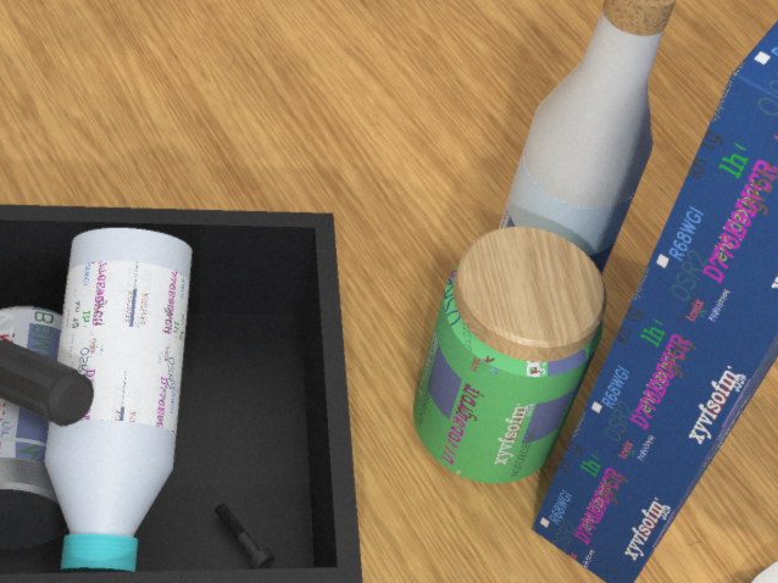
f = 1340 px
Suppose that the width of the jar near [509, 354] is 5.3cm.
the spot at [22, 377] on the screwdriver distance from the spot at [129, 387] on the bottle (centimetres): 3.2
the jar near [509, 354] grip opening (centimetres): 5.3
